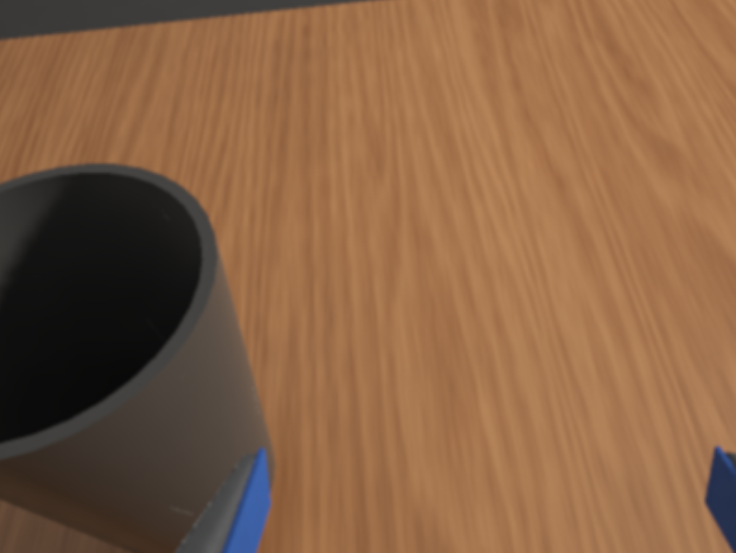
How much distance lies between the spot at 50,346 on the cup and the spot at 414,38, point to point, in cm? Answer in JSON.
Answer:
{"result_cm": 24.6}
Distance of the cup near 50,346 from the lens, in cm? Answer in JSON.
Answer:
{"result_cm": 18.6}
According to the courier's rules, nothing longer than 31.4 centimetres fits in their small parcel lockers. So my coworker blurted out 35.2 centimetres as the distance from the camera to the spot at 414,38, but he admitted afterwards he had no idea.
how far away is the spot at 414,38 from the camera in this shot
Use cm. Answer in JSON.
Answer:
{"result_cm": 35.3}
